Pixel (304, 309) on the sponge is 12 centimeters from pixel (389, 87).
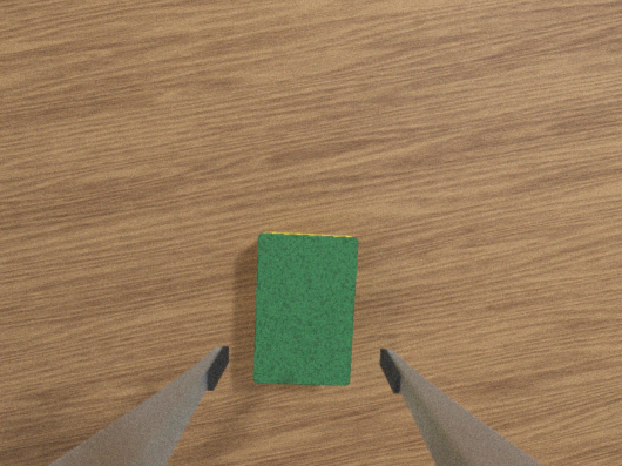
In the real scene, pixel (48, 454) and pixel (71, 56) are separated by 20.6 centimeters, point to point.
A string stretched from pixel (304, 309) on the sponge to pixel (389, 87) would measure 12 centimeters.
